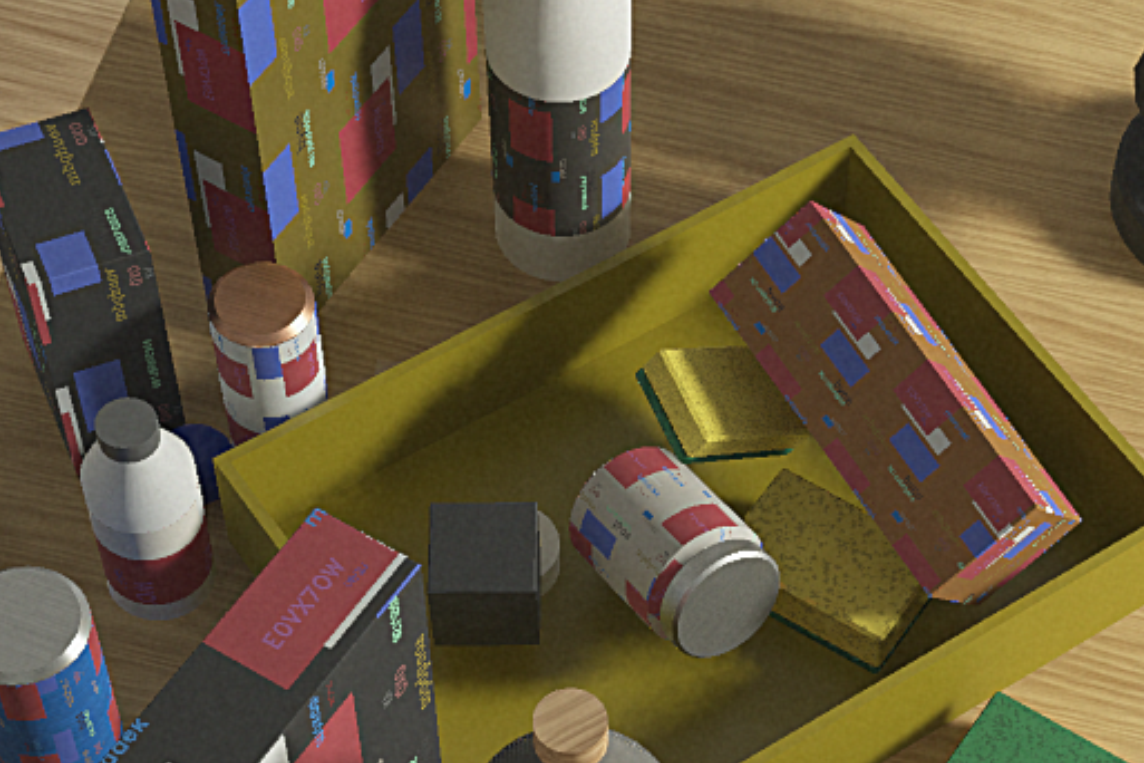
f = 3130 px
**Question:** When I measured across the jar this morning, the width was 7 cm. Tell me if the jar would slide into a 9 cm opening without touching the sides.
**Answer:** Yes.

